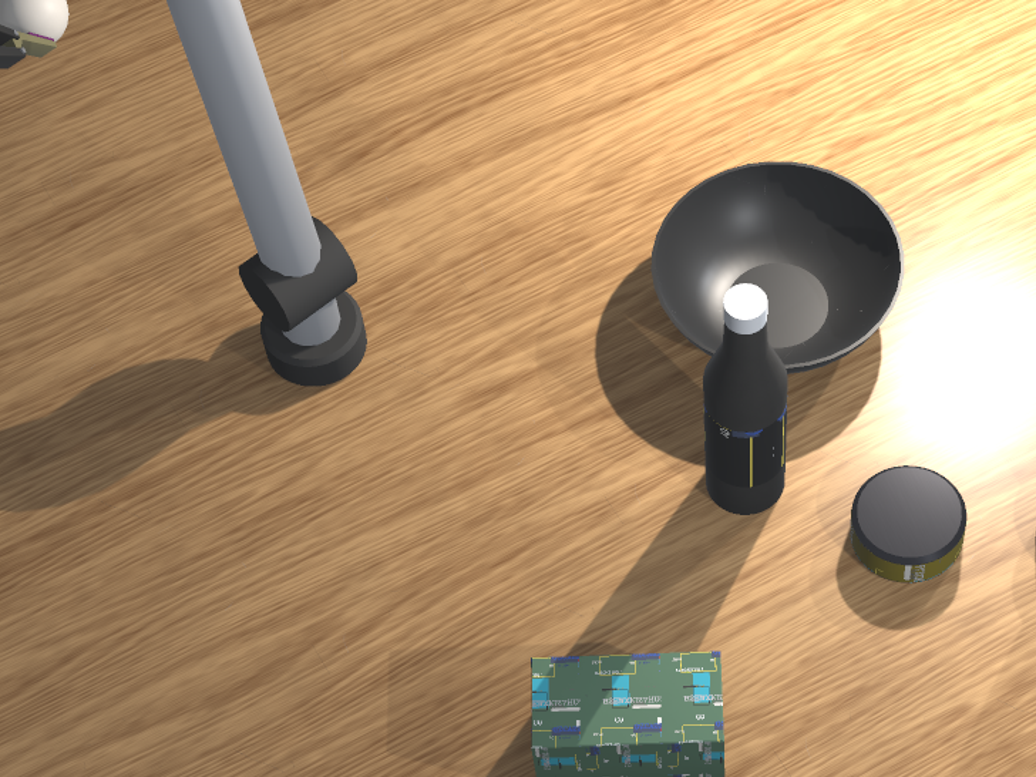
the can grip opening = 0.08 m
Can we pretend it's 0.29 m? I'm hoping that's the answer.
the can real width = 0.08 m
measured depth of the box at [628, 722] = 1.77 m
